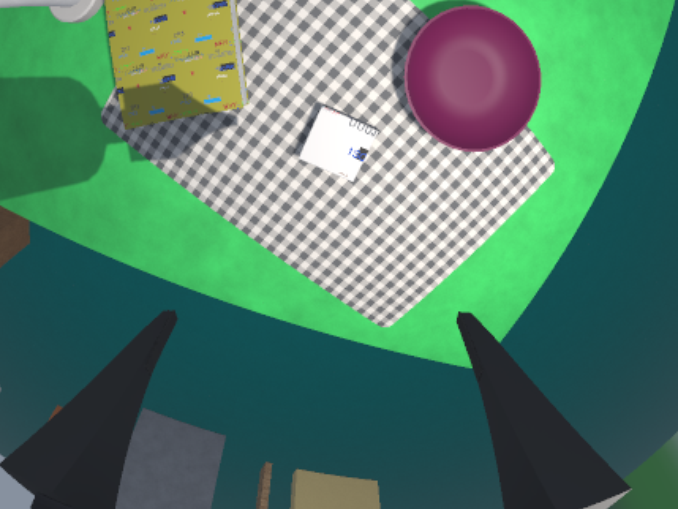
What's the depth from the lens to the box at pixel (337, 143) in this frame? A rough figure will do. 0.39 m
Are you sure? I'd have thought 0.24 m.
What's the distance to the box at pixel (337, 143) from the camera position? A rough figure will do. 0.39 m
